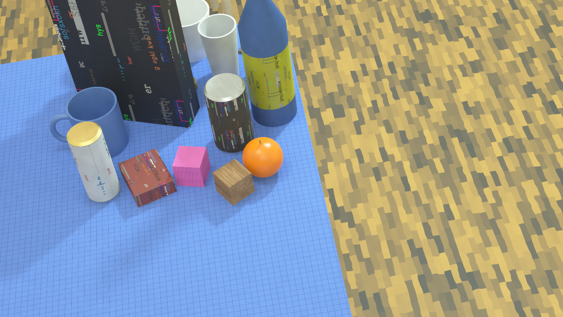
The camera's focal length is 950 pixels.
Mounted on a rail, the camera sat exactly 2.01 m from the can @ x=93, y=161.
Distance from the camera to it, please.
2.01 m
